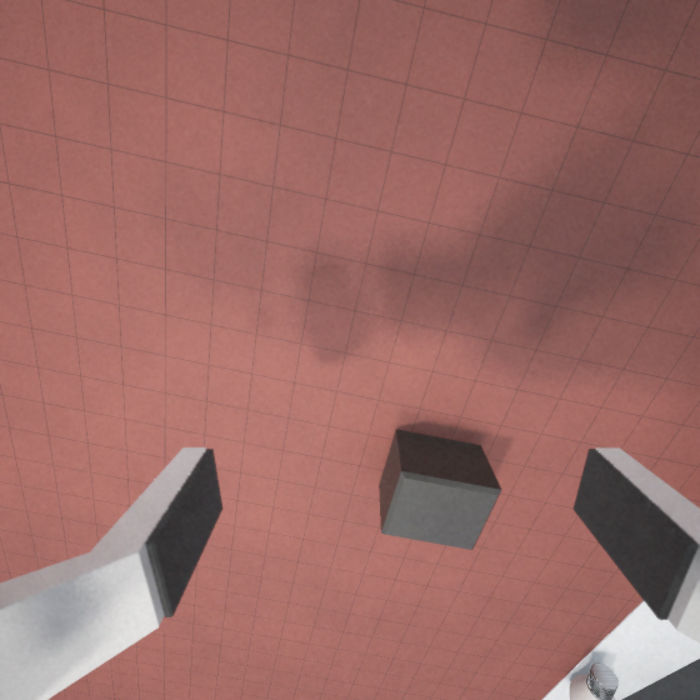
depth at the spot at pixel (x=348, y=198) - 0.109m
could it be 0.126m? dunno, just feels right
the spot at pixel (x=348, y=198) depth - 0.109m
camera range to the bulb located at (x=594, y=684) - 0.183m
